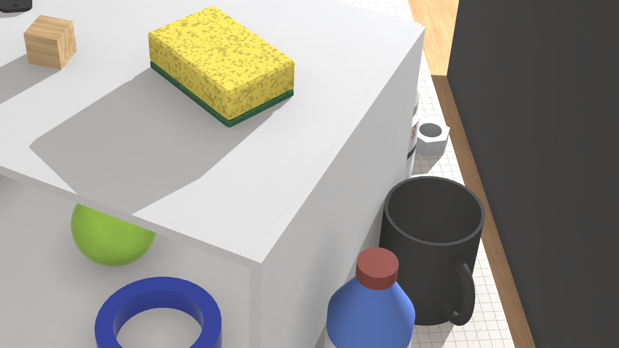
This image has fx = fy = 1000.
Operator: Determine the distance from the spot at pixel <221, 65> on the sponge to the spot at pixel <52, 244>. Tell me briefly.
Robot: Approximately 33 cm.
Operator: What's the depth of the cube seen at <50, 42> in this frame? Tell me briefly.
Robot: Roughly 73.7 cm.
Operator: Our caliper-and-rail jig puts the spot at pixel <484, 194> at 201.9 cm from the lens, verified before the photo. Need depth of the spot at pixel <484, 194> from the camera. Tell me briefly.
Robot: Using the given value, 201.9 cm.
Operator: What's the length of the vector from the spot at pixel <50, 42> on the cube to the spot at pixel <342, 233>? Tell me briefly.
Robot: It comes to 26.2 cm.
